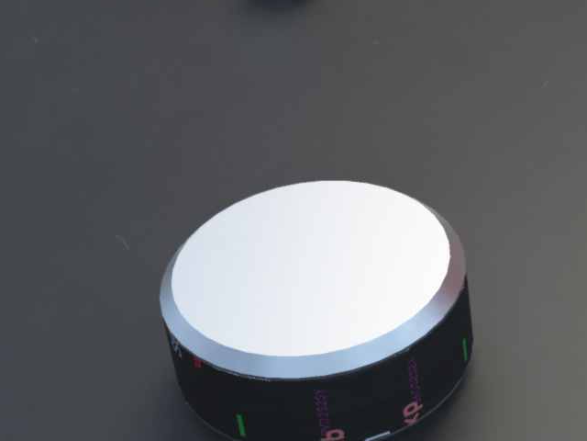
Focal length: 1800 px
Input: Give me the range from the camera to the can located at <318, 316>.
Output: approx. 0.475 meters
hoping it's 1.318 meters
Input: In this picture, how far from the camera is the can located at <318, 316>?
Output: approx. 0.475 meters
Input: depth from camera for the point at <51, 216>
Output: approx. 0.591 meters
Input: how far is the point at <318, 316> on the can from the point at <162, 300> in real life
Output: approx. 0.047 meters
